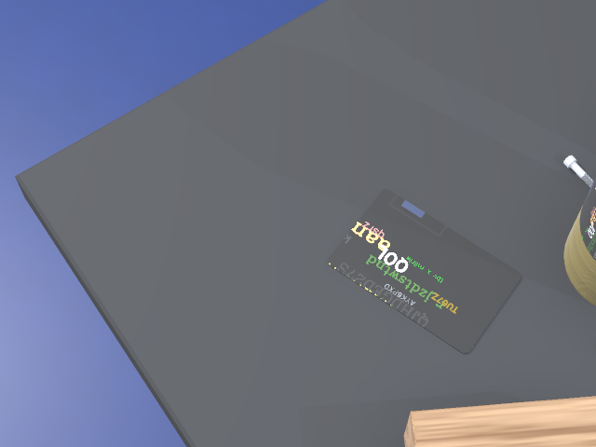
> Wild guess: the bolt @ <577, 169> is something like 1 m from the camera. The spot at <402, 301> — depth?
Maybe 0.61 m.
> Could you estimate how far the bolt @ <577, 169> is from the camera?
The camera is 0.64 m from the bolt @ <577, 169>.
